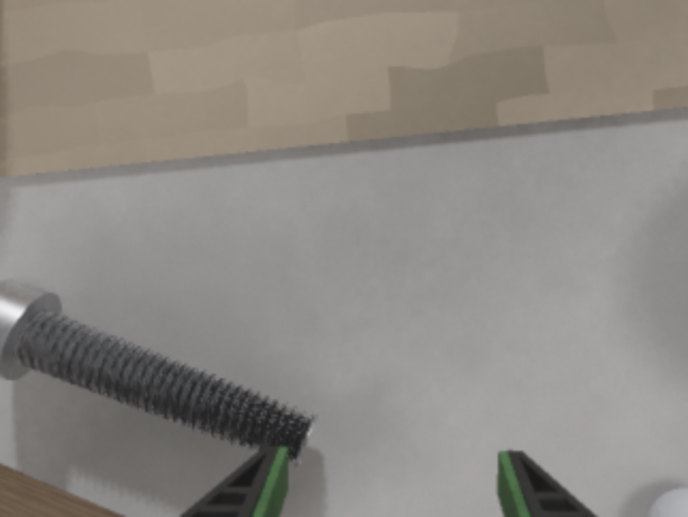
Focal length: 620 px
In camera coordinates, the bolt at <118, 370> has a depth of 20.4 cm.
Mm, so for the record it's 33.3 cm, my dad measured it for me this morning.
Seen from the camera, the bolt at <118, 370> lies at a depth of 33.3 cm.
